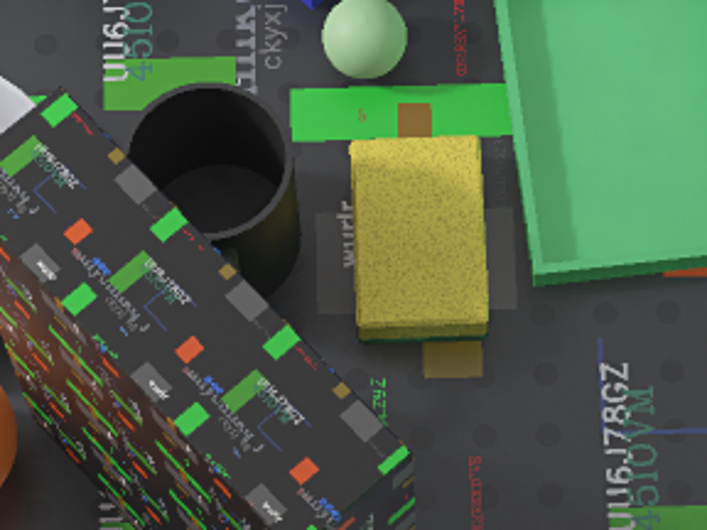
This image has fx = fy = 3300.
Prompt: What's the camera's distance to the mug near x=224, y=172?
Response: I'd say 5.1 feet.

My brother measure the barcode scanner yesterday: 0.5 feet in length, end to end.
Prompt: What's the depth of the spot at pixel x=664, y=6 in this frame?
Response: I'd say 5.2 feet.

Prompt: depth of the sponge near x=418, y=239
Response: 5 feet, roughly.

